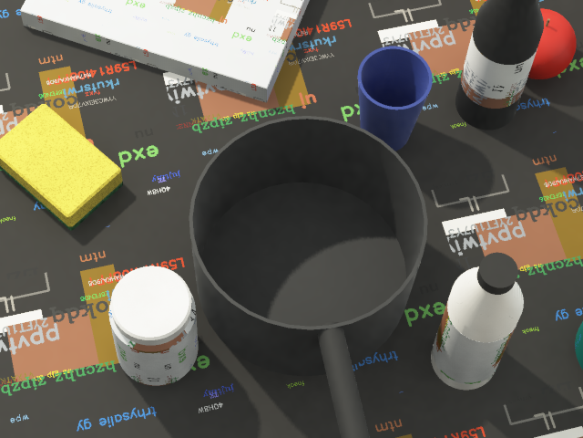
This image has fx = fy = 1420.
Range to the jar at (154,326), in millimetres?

That's 1146 millimetres.

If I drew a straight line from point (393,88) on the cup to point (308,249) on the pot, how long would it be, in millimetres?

Estimated: 176 millimetres.

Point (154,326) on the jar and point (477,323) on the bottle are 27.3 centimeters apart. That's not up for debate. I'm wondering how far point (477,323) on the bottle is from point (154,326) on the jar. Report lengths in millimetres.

The stated value is 273 millimetres.

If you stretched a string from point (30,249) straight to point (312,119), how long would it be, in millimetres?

302 millimetres

